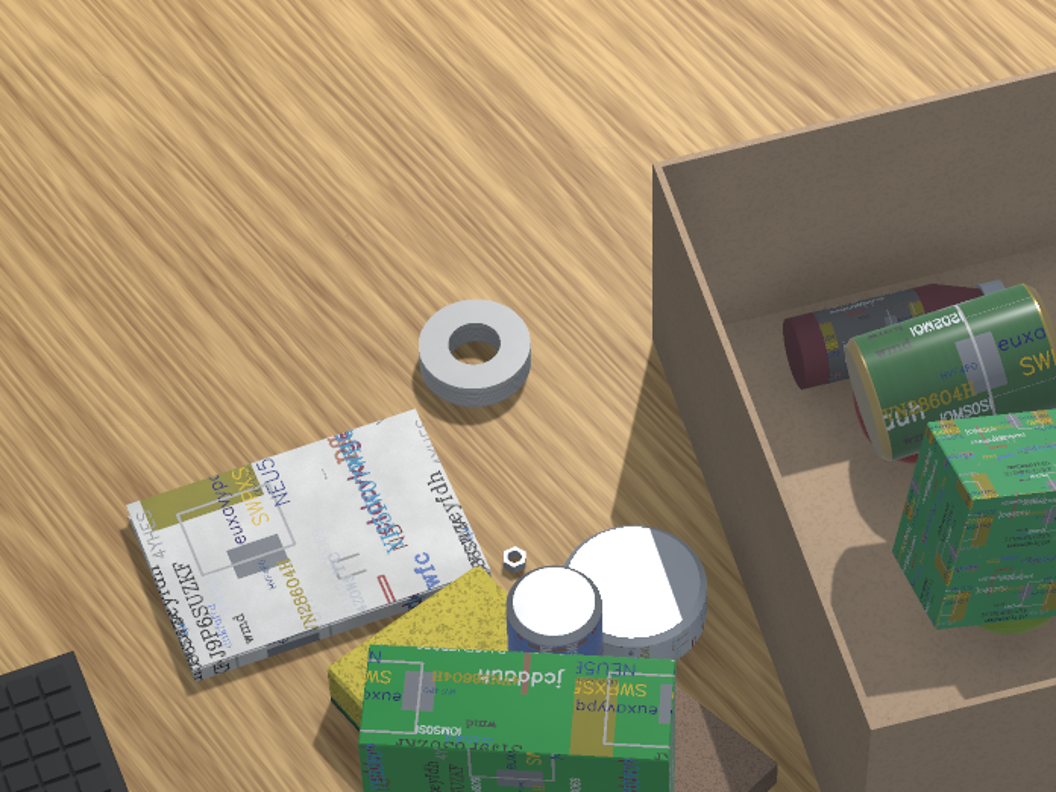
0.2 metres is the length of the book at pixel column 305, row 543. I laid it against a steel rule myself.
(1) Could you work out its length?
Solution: 0.2 metres end to end.
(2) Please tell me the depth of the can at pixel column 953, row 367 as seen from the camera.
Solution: 2.43 metres.
